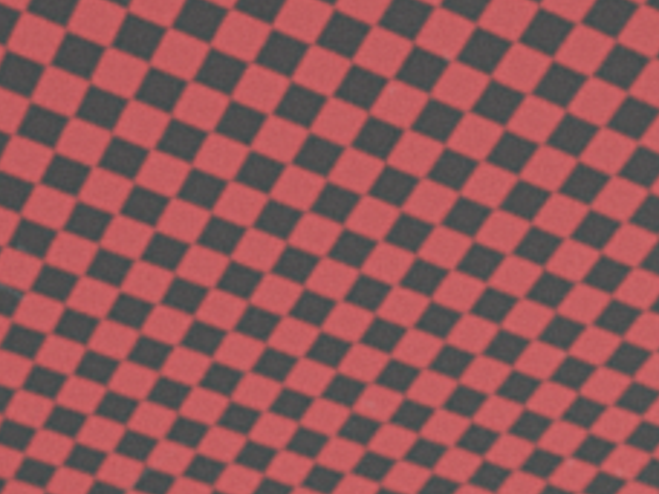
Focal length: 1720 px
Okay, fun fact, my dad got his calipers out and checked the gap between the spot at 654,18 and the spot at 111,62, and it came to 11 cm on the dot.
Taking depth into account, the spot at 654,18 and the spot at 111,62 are 11 cm apart.
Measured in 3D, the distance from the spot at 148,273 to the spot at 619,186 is 10 cm.
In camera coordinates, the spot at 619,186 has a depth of 38 cm.
